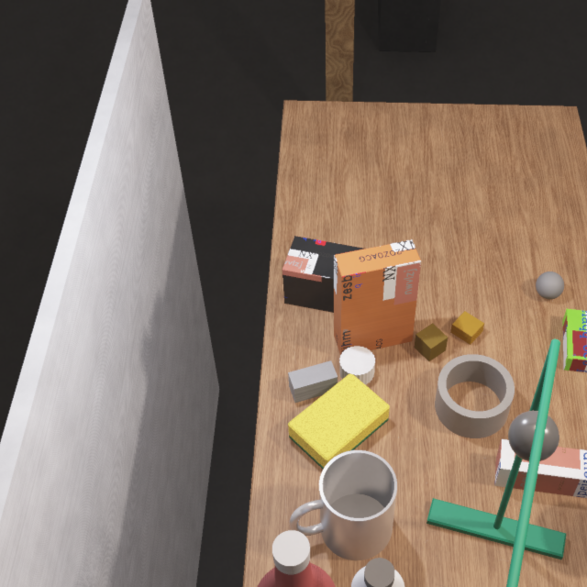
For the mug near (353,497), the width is 9.1 centimeters.
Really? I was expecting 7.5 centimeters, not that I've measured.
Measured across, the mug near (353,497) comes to 9.1 centimeters.
